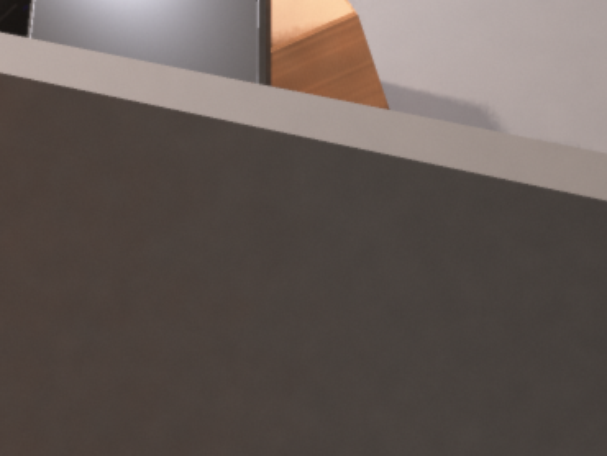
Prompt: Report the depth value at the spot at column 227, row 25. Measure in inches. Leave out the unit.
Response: 31.9

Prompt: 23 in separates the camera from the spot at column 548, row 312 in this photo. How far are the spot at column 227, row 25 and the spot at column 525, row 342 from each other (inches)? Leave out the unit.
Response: 8.9

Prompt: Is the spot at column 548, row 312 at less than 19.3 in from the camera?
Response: no

